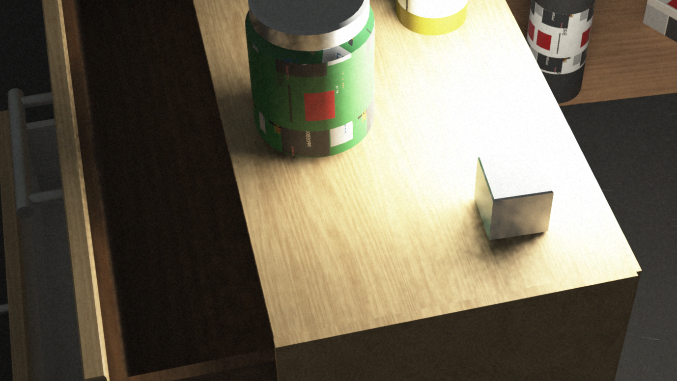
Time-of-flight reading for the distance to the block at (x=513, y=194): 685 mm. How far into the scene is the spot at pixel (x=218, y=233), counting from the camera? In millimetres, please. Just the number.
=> 856
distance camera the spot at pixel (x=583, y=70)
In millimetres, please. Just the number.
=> 1252
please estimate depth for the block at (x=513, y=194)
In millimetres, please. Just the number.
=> 685
